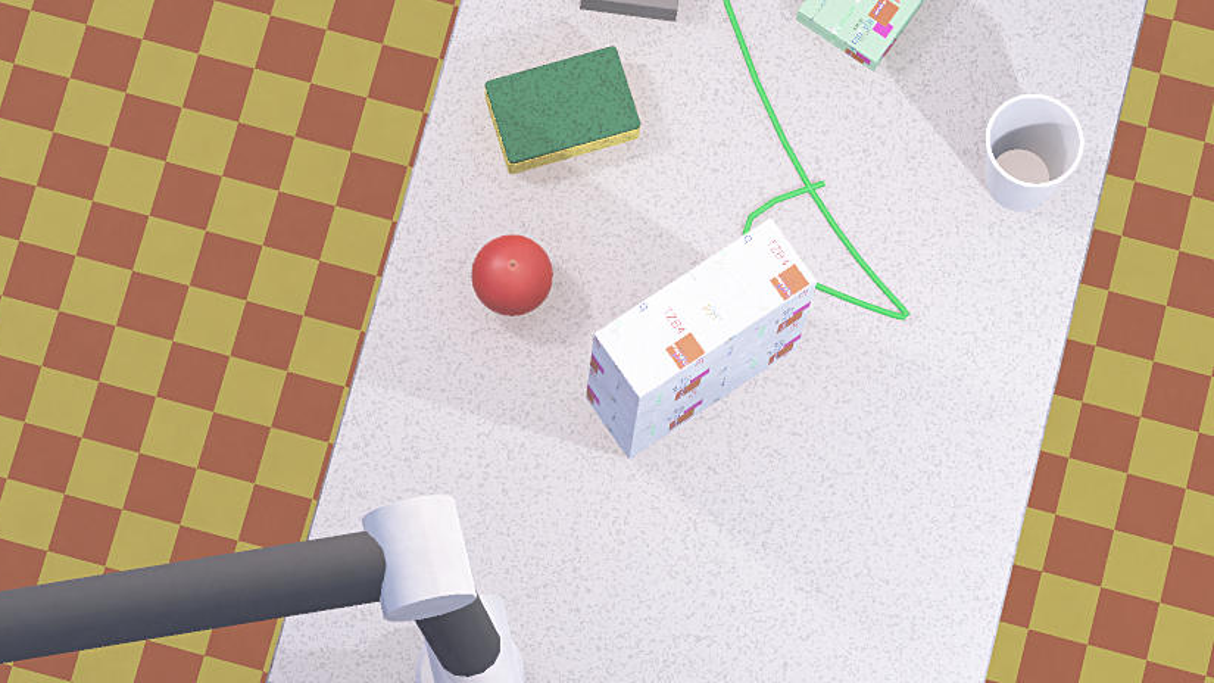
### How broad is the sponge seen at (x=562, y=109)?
I'd say 0.08 m.

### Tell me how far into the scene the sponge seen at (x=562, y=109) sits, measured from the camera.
Its depth is about 3.78 m.

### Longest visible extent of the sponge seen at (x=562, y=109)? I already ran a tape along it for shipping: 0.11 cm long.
It looks closer to 0.11 m, so I'd double-check that 0.11 cm.

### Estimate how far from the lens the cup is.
I'd estimate 3.8 m.

